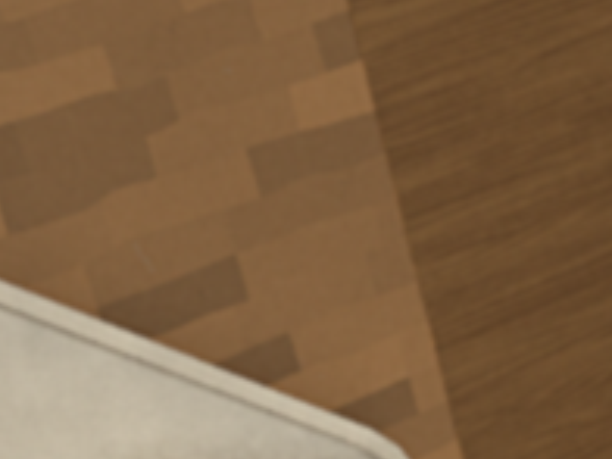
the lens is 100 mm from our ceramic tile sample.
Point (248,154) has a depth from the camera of 274 mm.
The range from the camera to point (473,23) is 1075 mm.
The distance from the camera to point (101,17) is 253 mm.
